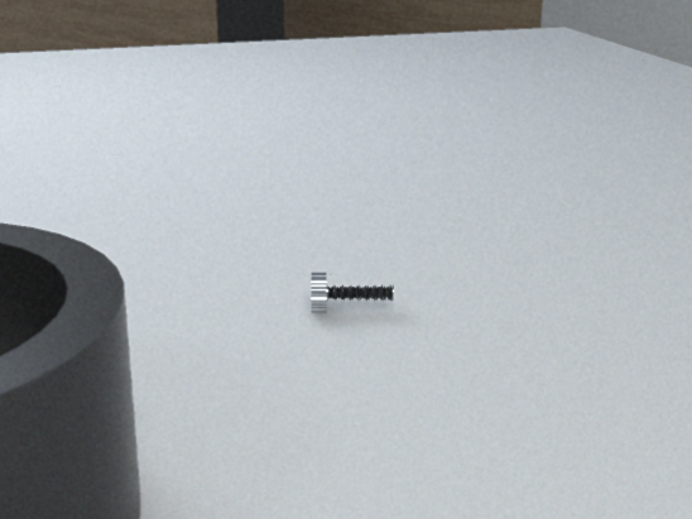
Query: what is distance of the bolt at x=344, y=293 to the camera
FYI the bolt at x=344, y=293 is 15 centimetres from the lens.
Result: 15 centimetres
